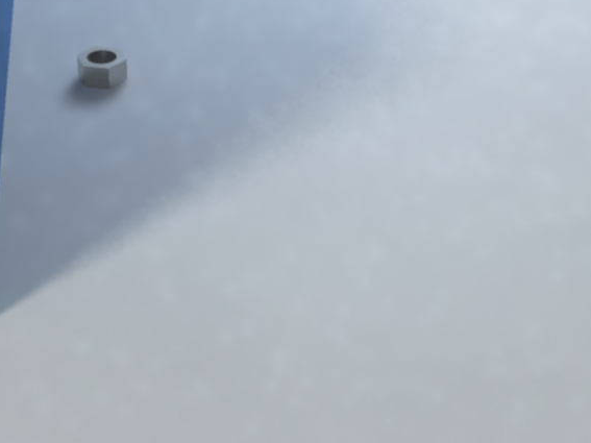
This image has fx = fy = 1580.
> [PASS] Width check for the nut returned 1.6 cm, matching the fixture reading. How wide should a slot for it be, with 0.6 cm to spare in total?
2.2 cm.
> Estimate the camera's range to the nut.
52.2 cm.
